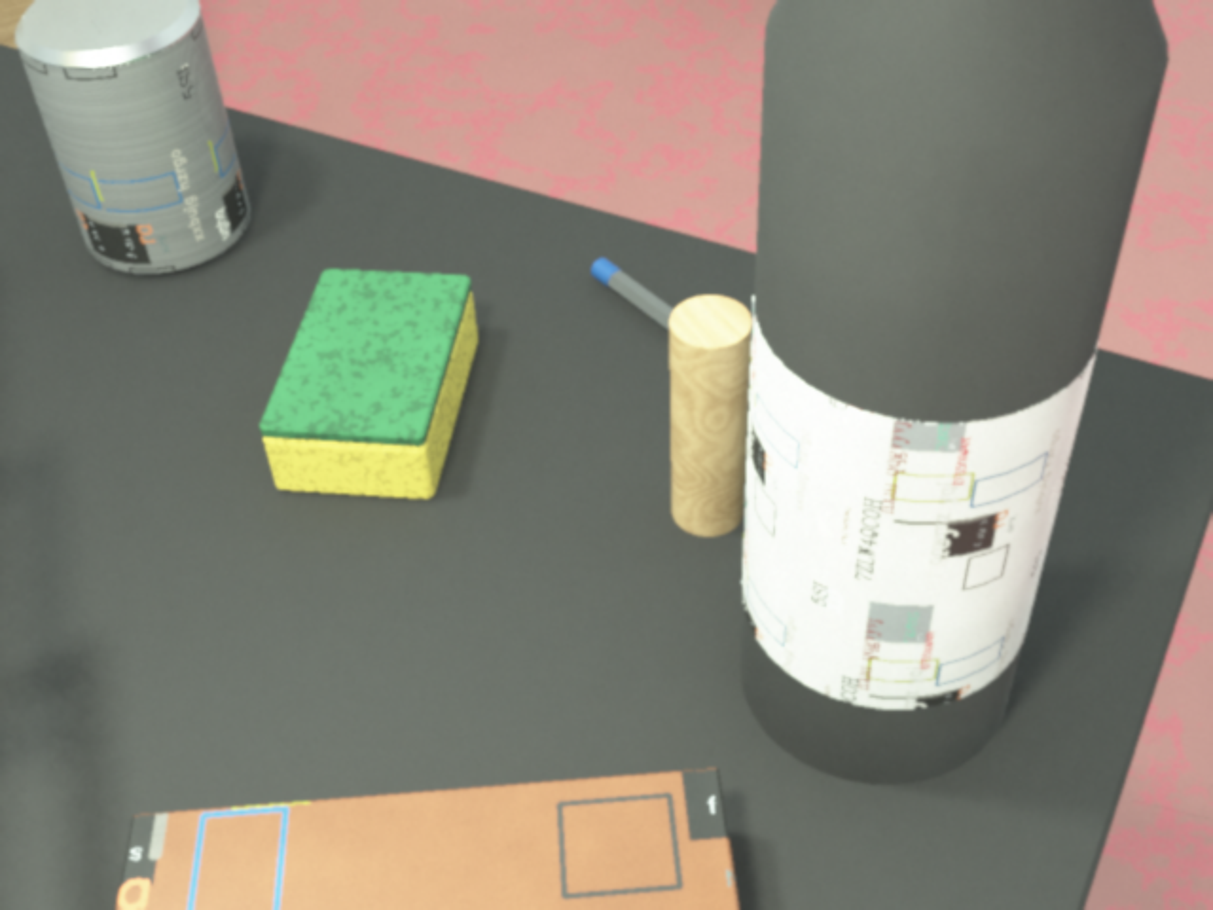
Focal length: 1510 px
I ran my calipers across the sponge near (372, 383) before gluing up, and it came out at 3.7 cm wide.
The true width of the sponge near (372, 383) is 3.7 cm.
